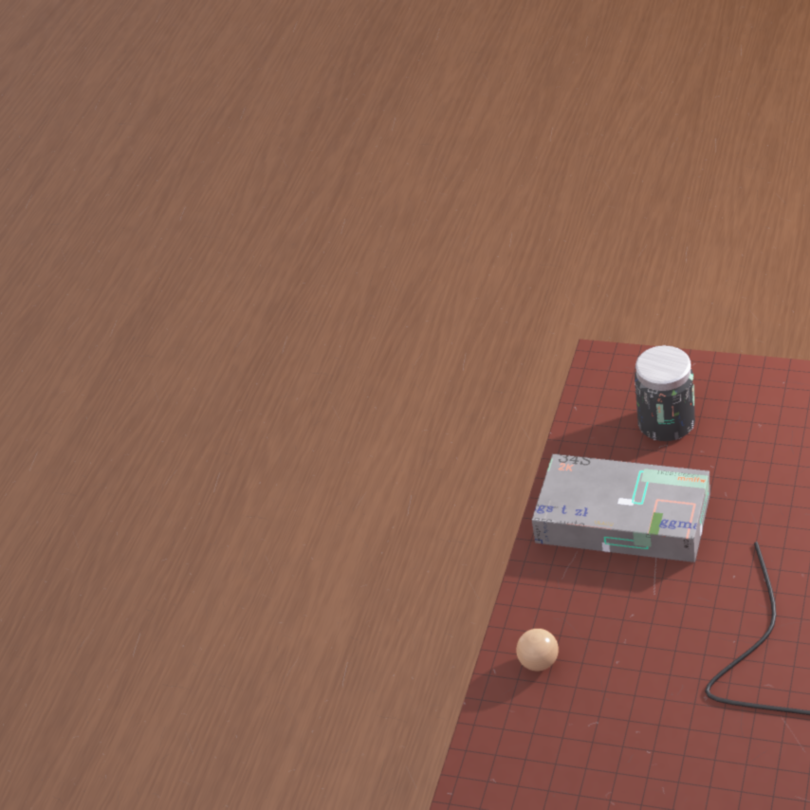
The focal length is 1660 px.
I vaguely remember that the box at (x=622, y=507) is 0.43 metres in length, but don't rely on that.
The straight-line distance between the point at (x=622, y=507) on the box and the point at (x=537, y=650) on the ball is 0.2 metres.
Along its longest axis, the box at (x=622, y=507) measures 0.18 metres.
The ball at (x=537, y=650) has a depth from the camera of 1.68 metres.
